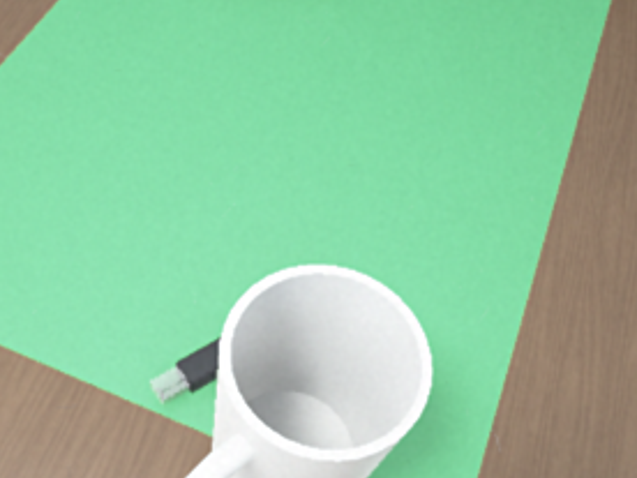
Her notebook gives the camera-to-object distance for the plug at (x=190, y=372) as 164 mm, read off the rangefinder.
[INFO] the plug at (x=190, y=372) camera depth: 164 mm
